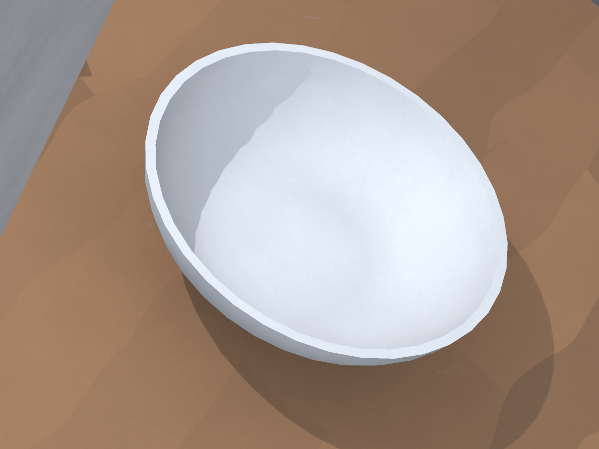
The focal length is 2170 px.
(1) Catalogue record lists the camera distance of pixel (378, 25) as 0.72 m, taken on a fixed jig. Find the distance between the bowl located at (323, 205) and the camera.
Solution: roughly 0.655 m
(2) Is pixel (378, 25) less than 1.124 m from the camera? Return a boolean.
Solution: true
